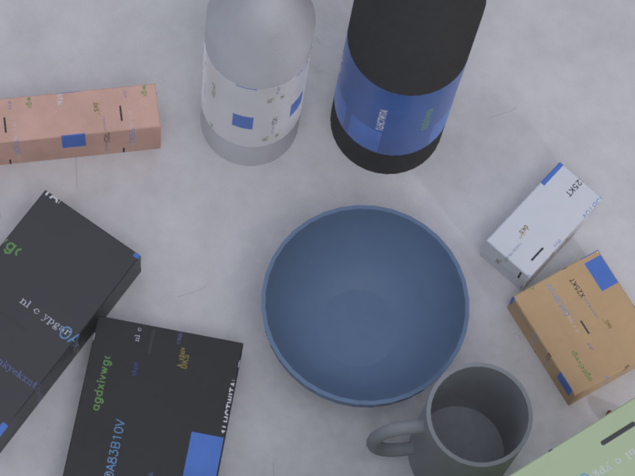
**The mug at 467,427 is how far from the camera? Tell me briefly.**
1.56 m from the camera.

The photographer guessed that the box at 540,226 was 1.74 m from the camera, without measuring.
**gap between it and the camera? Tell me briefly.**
About 1.58 m from the camera.

